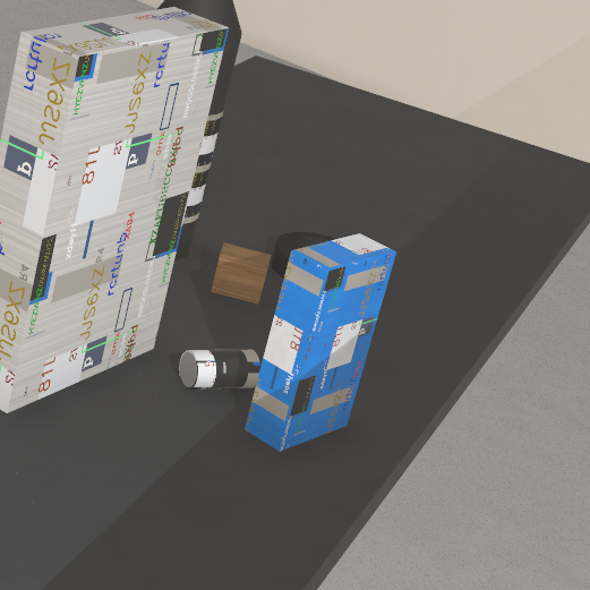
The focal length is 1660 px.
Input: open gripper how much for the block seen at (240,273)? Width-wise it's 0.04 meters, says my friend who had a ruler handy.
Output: 0.04 meters
